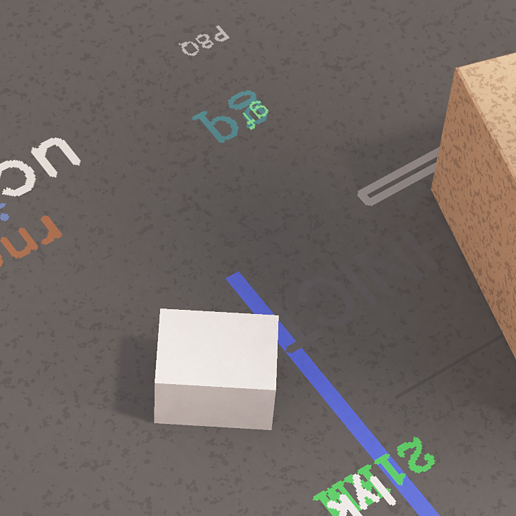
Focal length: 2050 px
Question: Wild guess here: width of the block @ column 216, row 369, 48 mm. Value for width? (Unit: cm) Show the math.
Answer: Distance ≈ 65.4 cm
Endpoints: (156, 365), (275, 372)
Span in the image = √((275 - 156)² + (372 - 365)²) = 119 px
Physical span = distance × span in the image / focal length = 65.4 × 119 / 2050 = 3.8 cm
